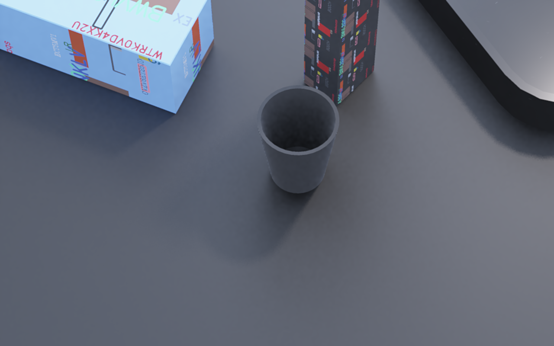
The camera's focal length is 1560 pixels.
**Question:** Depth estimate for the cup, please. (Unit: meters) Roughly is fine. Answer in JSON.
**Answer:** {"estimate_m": 1.3}

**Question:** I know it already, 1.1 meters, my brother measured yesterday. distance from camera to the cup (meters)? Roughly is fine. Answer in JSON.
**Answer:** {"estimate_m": 1.1}

